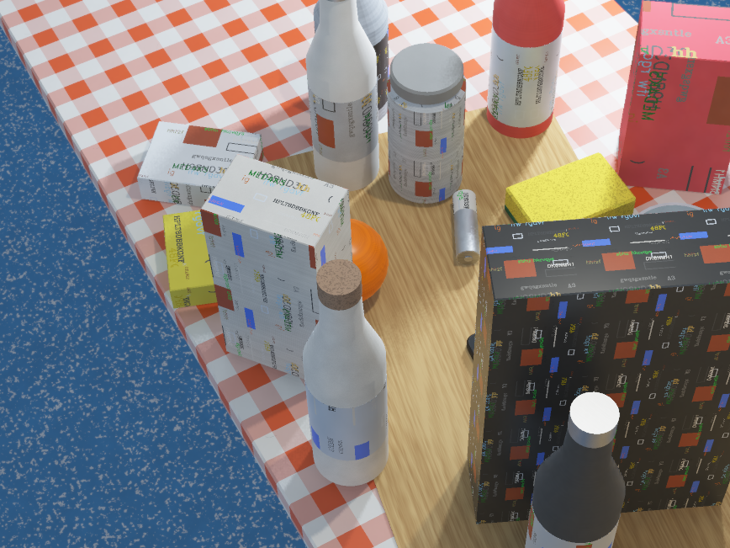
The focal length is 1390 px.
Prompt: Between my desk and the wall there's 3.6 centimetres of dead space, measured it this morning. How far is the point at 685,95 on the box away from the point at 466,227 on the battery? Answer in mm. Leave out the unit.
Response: 216

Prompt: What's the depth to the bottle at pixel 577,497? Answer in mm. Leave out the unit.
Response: 895

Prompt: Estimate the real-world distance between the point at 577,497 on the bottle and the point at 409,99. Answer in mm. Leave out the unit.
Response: 401

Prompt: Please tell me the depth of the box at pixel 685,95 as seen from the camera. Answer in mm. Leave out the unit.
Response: 1167

